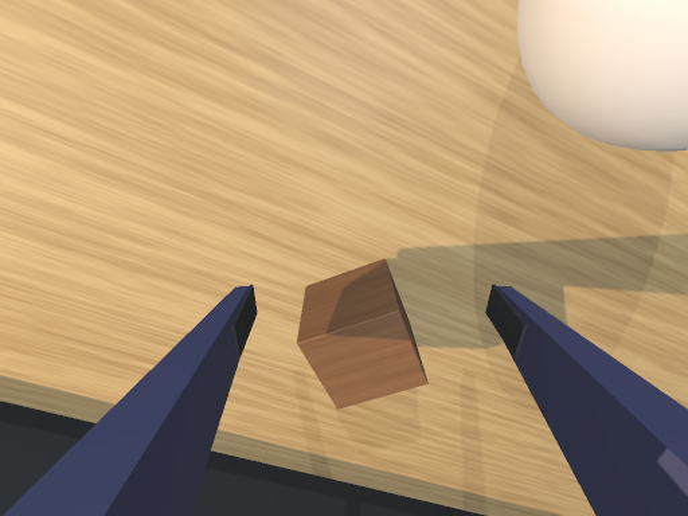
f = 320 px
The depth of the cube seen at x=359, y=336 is 11 centimeters.
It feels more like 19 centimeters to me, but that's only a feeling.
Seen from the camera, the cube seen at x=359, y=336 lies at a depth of 11 centimeters.
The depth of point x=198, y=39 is 10 centimeters.
